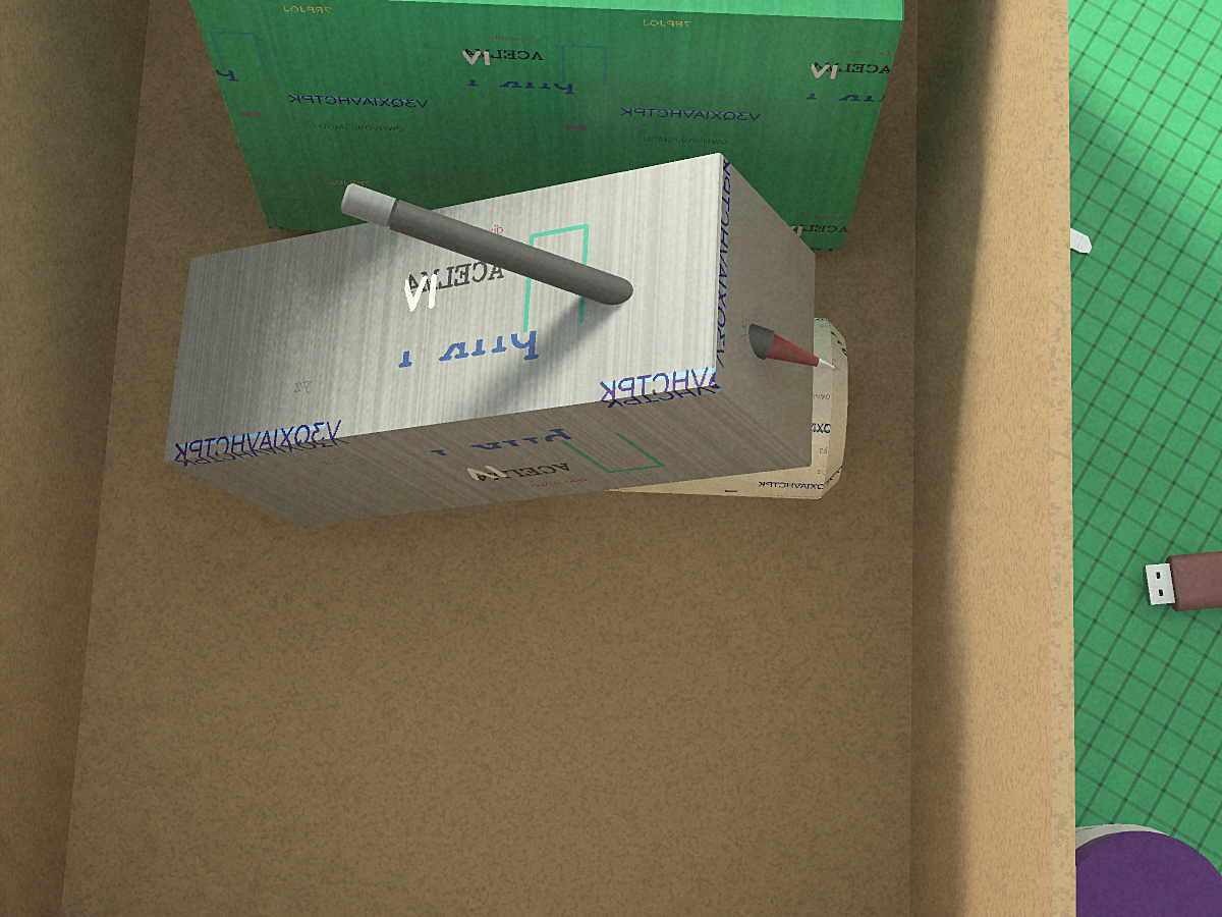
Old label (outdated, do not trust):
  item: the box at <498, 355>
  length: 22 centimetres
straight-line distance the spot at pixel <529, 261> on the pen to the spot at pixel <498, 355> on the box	3 centimetres
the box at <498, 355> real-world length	20 centimetres
